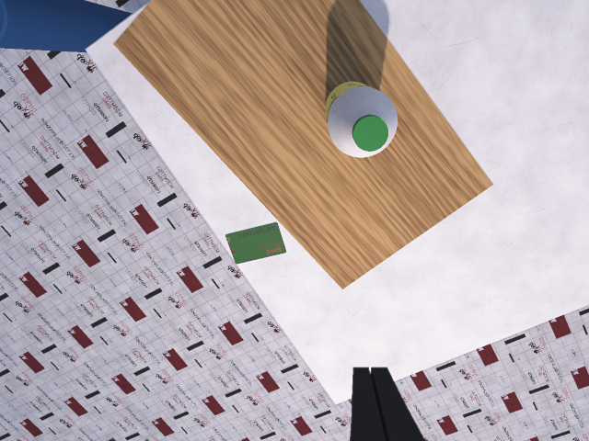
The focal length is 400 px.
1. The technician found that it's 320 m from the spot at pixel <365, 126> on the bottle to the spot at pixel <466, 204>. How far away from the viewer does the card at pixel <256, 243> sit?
~624 mm.
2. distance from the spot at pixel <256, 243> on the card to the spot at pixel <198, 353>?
~1077 mm.
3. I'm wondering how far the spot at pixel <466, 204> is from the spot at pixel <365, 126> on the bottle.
Roughly 316 mm. The 320 m figure must have the wrong number or unit.
